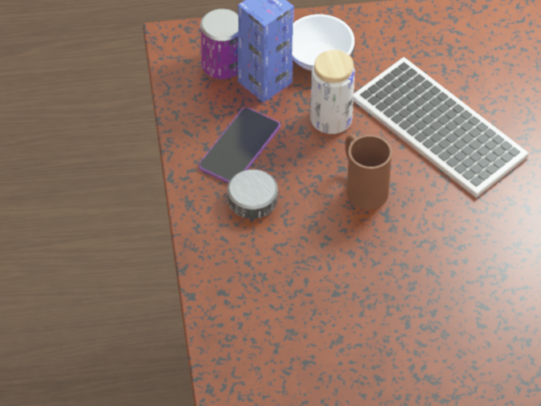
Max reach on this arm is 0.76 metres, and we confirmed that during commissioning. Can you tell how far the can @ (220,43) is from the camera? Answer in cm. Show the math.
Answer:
Real size ≈ 12.6 cm
Endpoints: (219, 9), (219, 79)
Size in the image = 79 - 9 = 70 px
Focal length ≈ 2540 px
Distance from the camera = focal length · real size / size in the image = 2540 · 12.6 / 70 = 457.2 cm
